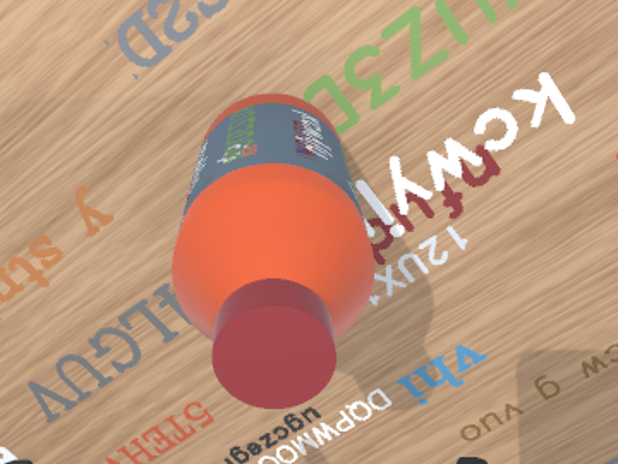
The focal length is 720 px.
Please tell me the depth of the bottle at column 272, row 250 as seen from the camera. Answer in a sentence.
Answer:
The bottle at column 272, row 250 has a depth from the camera of 0.186 m.
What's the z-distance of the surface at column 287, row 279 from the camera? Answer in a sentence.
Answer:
The distance from the camera to the surface at column 287, row 279 is 0.182 m.
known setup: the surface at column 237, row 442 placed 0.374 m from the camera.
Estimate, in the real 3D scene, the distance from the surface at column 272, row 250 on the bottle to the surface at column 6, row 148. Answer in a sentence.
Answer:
Going straight from the surface at column 272, row 250 on the bottle to the surface at column 6, row 148 covers 0.166 m.
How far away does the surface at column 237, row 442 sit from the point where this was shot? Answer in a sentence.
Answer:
The camera is separated from the surface at column 237, row 442 by 0.374 m.
